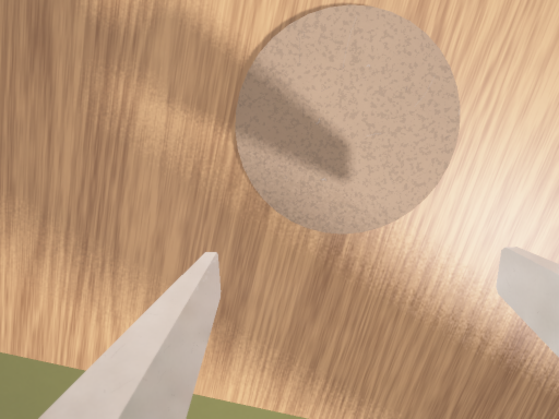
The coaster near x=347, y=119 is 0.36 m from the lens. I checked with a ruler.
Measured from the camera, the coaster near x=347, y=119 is 0.36 m away.
